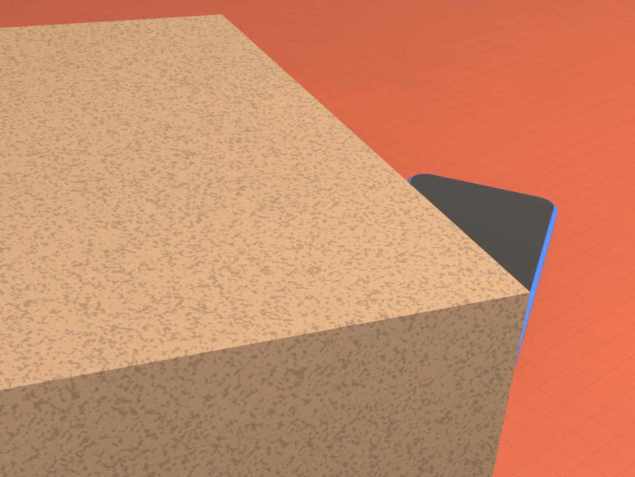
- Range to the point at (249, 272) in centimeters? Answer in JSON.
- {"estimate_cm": 32}
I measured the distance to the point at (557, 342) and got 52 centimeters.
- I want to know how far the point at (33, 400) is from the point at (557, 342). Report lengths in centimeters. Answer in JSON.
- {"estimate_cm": 29}
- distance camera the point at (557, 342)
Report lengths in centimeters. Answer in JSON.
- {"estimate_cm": 52}
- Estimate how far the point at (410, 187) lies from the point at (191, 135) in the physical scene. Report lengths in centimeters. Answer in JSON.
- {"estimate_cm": 8}
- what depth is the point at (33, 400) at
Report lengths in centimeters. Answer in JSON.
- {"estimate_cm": 29}
